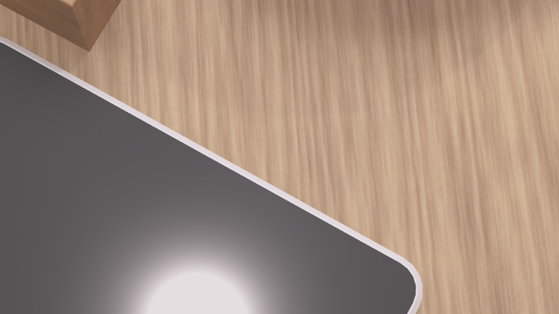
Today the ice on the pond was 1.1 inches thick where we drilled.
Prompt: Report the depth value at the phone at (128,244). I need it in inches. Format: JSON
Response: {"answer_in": 12.4}

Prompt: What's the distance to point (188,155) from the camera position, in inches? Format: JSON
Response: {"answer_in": 12.6}

